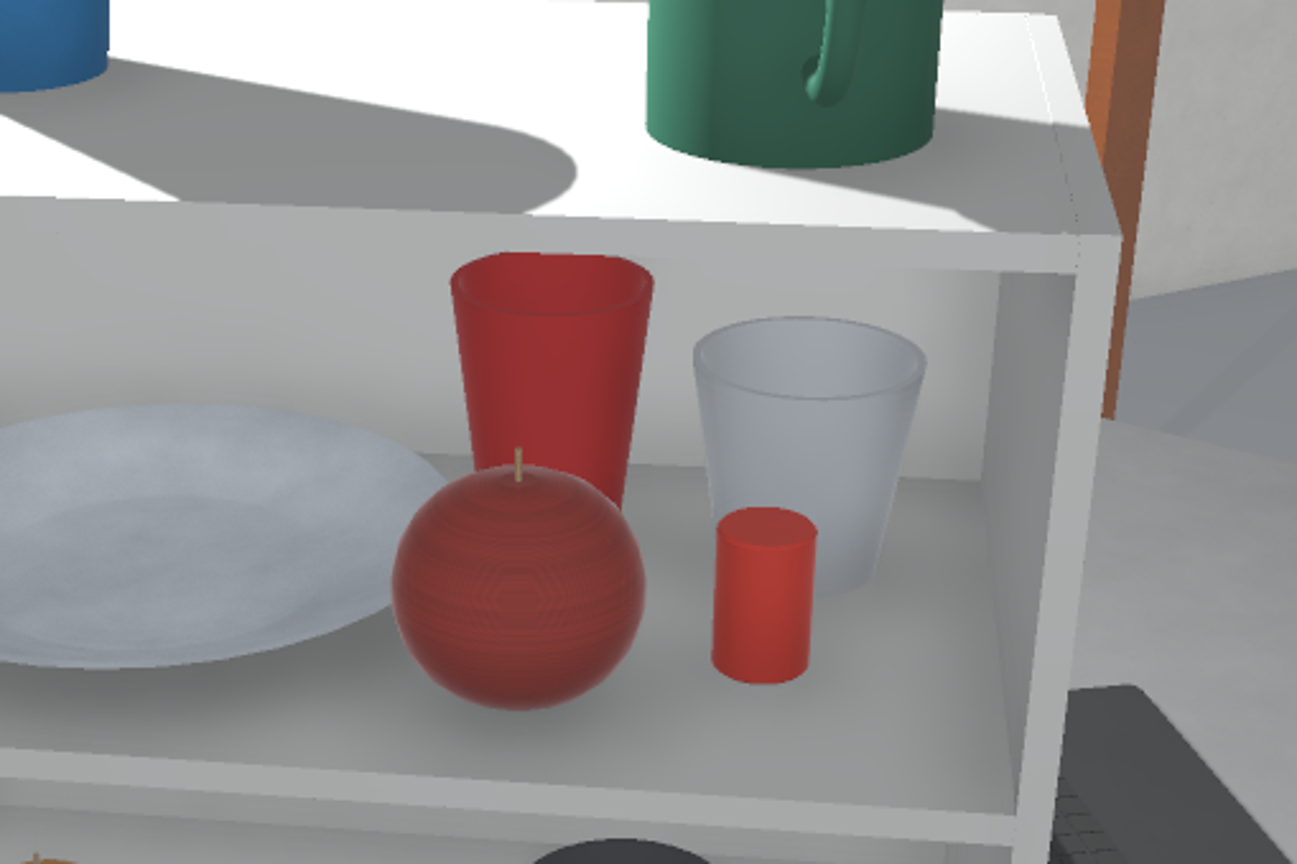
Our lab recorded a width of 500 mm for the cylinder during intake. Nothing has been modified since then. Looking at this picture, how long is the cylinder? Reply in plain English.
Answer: 56 mm end to end.
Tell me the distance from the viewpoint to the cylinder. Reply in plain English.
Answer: 760 mm, roughly.
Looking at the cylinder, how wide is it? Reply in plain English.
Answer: That 500 mm doesn't fit this picture. I'd estimate 31 mm.
